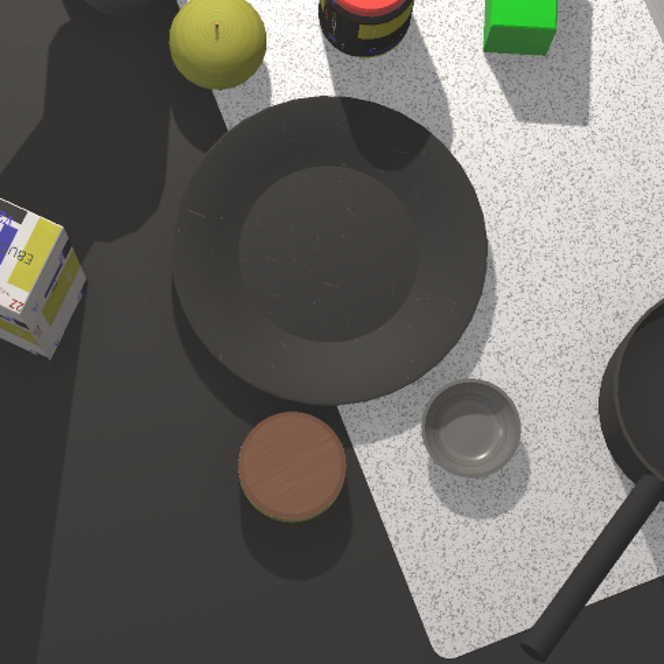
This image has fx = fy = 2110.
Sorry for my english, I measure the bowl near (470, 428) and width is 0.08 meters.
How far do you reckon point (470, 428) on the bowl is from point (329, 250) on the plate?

Straight line: 0.19 meters.

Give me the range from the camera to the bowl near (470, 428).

1.72 meters from the camera.

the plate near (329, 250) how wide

0.26 meters

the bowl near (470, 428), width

Using the given value, 0.08 meters.

